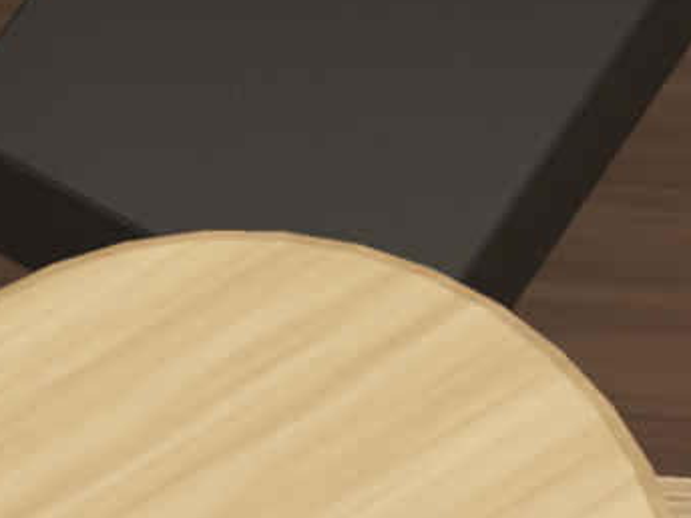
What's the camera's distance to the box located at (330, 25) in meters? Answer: 0.8 m or so.
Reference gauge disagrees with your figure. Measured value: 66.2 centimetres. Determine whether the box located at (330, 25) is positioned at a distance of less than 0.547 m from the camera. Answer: no
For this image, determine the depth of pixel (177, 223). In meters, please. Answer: The camera is 0.649 m from pixel (177, 223).
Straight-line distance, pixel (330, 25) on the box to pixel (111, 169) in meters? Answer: I get 0.032 m.
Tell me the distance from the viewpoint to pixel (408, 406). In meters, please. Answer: The camera is 0.399 m from pixel (408, 406).
